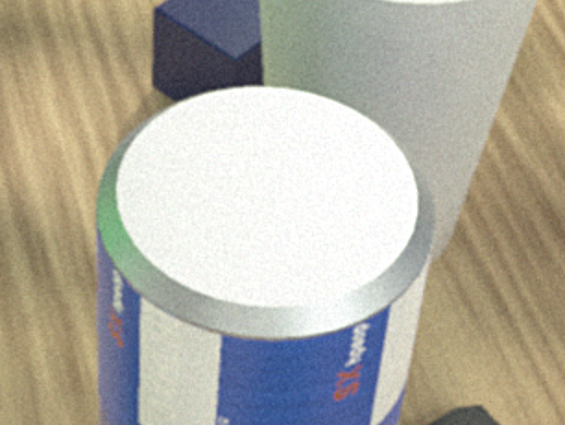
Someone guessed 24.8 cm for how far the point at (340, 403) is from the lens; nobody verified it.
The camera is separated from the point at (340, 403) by 34.6 cm.
